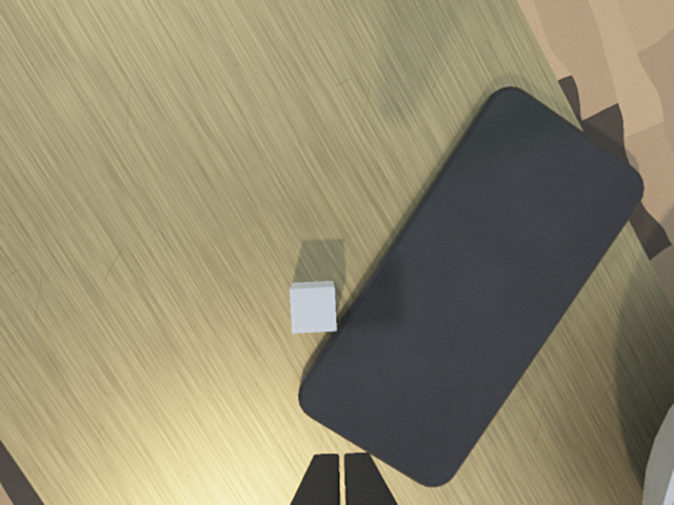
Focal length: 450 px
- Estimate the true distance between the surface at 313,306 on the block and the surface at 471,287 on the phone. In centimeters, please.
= 6.6
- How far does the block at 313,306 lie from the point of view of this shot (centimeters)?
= 17.5
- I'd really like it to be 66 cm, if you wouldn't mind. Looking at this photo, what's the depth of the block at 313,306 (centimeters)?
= 17.5
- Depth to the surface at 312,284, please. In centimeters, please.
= 18.4
